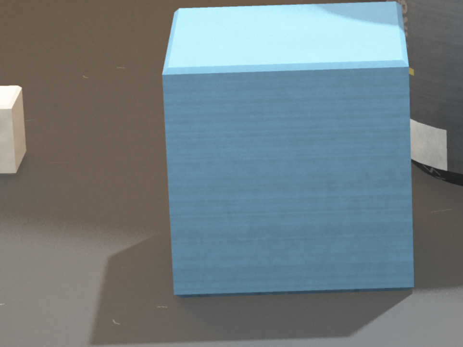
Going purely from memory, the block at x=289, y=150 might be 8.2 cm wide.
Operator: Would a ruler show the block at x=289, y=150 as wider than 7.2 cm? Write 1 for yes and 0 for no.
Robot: 0
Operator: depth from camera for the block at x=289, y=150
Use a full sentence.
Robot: Seen from the camera, the block at x=289, y=150 lies at a depth of 64.7 cm.
